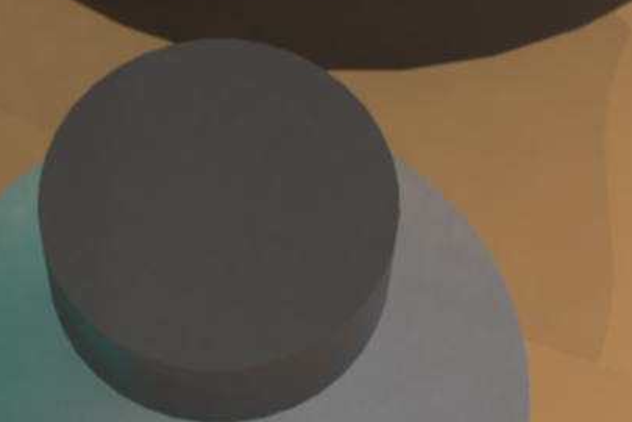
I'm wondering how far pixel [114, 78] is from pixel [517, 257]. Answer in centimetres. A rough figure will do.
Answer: 16
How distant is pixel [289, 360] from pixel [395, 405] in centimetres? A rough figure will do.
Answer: 3
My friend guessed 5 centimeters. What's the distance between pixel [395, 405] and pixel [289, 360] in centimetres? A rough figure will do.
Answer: 3
